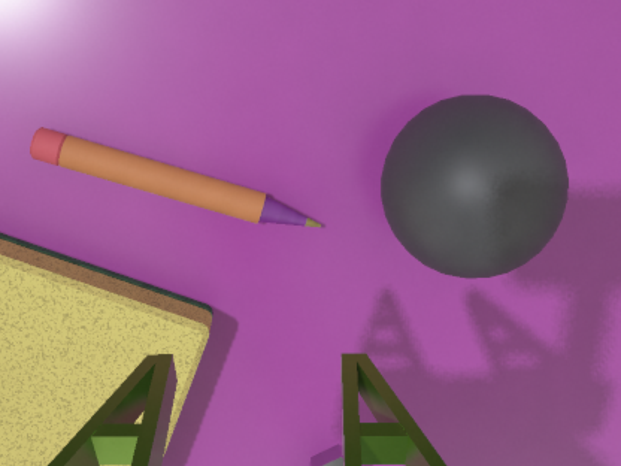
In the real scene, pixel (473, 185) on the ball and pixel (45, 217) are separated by 142 mm, point to point.
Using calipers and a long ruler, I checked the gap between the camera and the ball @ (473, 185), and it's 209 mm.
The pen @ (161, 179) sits 247 mm from the camera.
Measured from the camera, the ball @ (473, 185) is 209 mm away.
